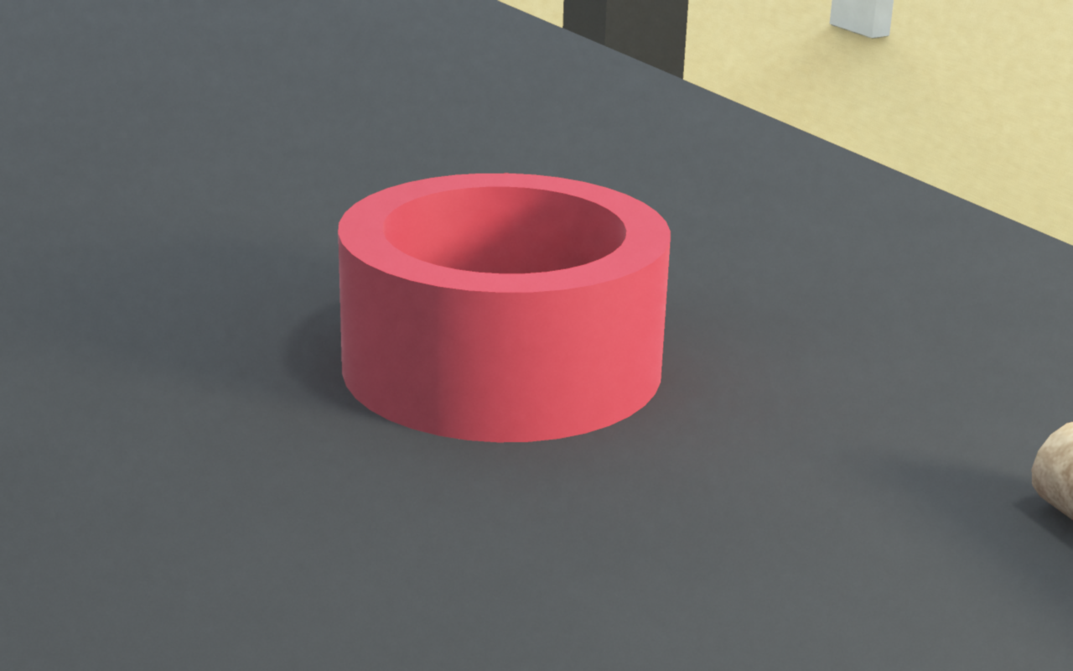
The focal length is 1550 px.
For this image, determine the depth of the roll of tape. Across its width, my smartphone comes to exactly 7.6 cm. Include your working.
Real size ≈ 9.9 cm
Opposite edges: (340, 307), (665, 307)
Apparent size = 665 - 340 = 325 px
Distance = focal length × real size / apparent size = 1550 × 9.9 / 325 = 47.2 cm
